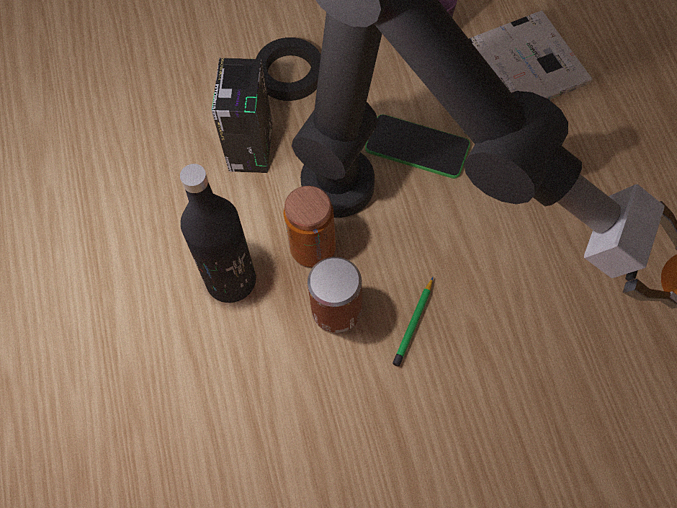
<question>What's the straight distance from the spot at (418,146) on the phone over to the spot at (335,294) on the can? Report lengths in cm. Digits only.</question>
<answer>34.3</answer>
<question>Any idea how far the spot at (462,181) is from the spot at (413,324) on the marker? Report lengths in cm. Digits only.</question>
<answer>26.3</answer>
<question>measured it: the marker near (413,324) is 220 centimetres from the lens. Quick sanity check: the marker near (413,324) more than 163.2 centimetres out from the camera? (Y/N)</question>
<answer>Y</answer>
